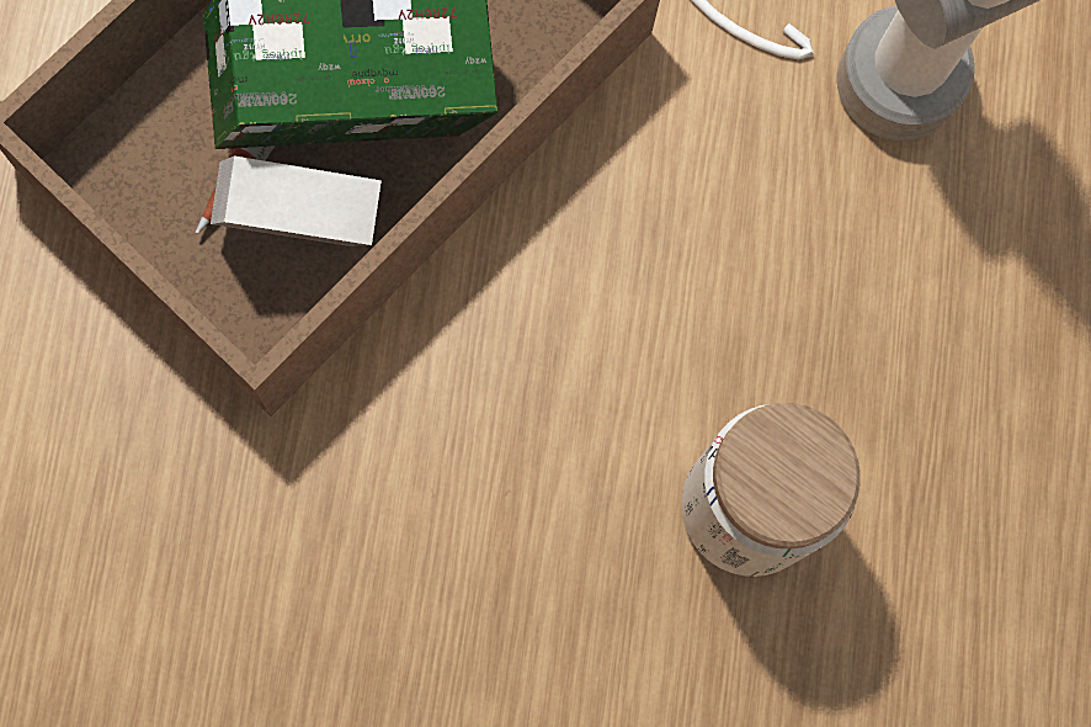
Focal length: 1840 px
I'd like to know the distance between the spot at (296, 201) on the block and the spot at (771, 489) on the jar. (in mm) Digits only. 279
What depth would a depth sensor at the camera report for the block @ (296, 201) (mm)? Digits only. 934
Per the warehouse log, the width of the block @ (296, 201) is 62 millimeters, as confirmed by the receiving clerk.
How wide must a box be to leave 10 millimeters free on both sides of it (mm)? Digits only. 82
